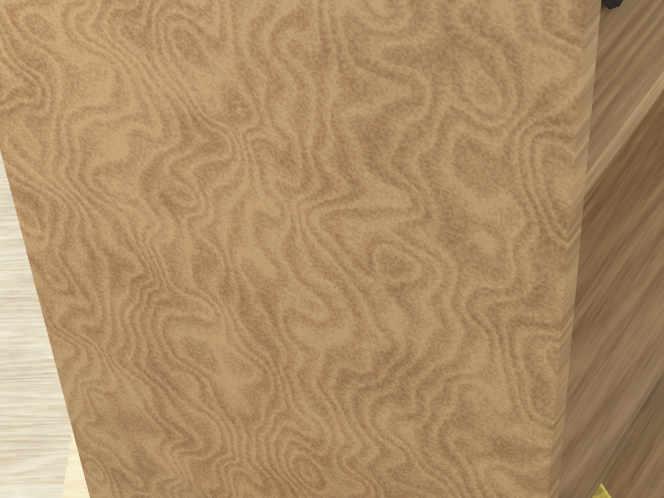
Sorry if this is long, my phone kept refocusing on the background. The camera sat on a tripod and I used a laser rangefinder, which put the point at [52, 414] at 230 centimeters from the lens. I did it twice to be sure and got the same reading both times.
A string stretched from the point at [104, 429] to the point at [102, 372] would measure 4.6 centimeters.
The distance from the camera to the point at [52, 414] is 230 centimeters.
